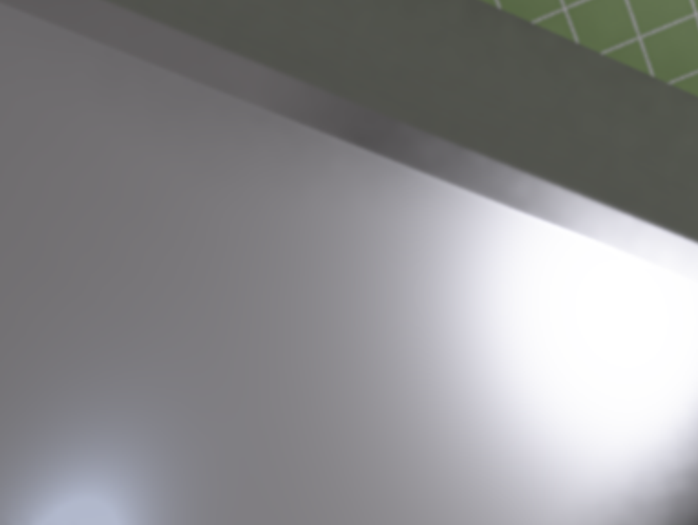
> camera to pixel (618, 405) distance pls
0.214m
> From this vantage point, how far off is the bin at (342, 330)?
0.209m
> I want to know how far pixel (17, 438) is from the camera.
0.23m
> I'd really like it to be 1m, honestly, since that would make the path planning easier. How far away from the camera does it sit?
0.23m
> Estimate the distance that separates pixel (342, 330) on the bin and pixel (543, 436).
0.053m
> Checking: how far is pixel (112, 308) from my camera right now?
0.21m
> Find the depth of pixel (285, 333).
0.21m
